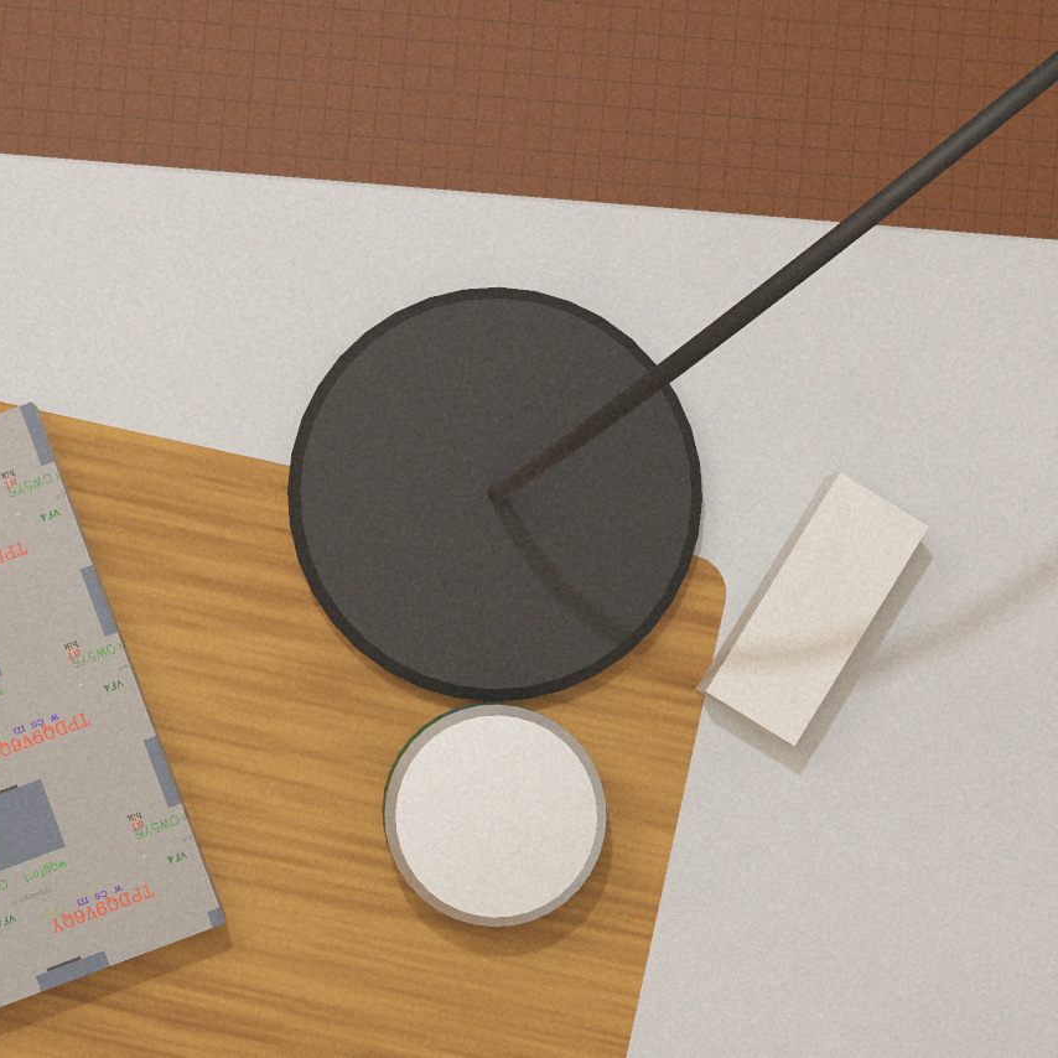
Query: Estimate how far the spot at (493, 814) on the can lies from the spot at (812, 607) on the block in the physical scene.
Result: 14.6cm
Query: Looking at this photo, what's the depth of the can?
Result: 115cm
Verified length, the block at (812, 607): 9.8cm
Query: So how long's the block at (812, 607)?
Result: 9.8cm
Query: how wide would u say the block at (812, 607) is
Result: 4.2cm
